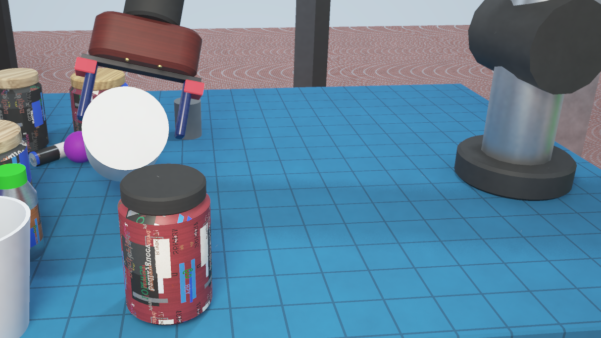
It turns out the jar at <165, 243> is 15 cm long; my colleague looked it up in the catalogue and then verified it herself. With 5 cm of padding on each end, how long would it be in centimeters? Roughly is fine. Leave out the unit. 25
